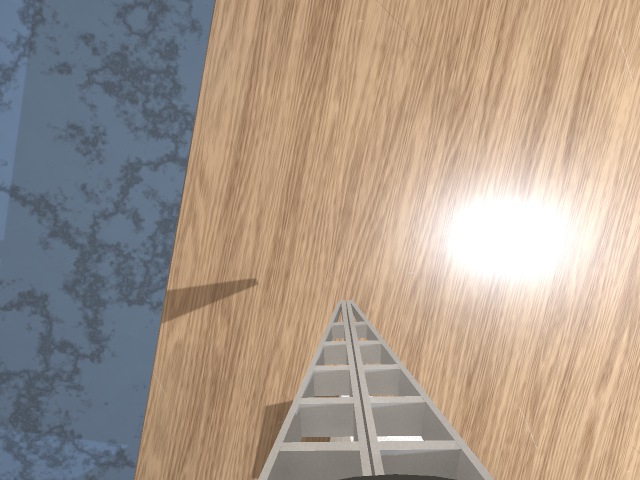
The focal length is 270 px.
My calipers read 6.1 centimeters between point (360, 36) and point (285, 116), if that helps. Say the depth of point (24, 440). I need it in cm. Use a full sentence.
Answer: Point (24, 440) is at a depth of 63.8 centimeters.
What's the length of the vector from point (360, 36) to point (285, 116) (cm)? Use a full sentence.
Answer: Between point (360, 36) and point (285, 116), the distance is 6.1 centimeters.
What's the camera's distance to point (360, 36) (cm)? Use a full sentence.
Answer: The camera sees point (360, 36) at a depth of 14.8 centimeters.
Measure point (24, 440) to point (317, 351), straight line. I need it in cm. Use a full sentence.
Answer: The 3D distance between point (24, 440) and point (317, 351) comes to 100.3 centimeters.
